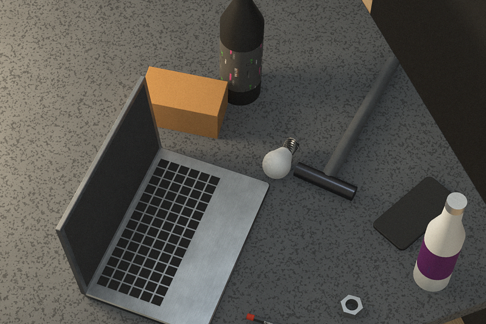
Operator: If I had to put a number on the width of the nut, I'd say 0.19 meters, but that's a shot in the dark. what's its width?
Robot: 0.04 meters
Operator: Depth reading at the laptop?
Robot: 1.84 meters
